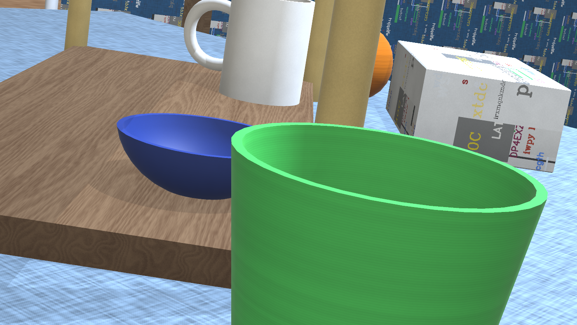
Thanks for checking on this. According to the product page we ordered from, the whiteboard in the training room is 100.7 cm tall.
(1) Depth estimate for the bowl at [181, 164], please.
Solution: 45.6 cm.
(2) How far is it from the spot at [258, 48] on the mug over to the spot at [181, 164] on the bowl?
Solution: 30.3 cm.
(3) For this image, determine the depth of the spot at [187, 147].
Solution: 53 cm.
